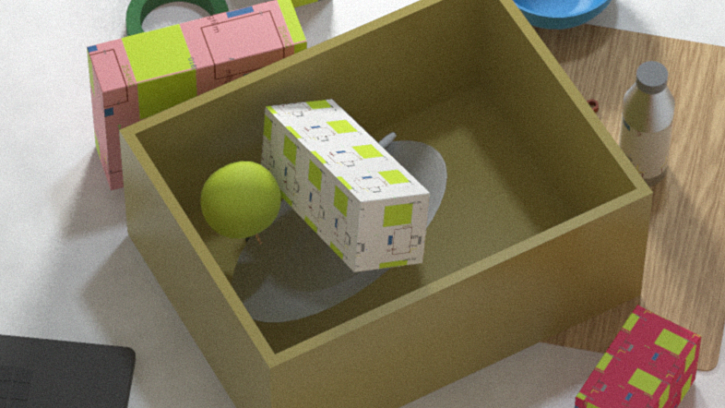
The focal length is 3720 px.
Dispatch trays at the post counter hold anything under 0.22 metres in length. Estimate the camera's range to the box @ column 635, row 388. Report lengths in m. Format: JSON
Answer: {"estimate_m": 3.42}
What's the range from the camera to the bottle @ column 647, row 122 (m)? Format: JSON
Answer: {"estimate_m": 3.56}
